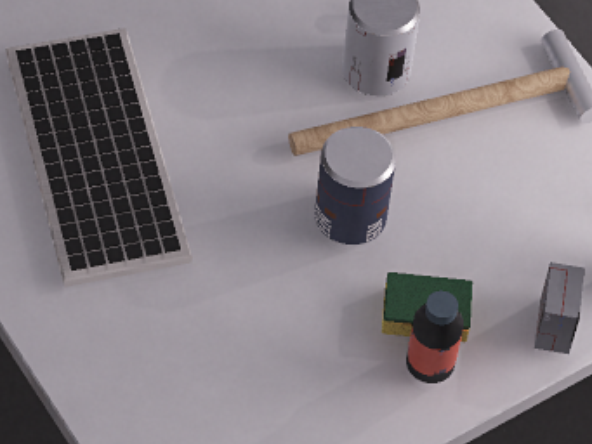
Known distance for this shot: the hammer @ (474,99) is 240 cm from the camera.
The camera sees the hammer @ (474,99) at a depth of 240 cm.
